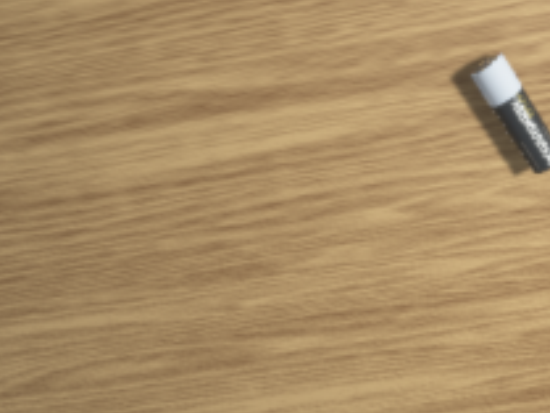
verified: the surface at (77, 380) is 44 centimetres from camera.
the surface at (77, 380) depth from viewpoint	44 centimetres
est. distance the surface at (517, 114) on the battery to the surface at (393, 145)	7 centimetres
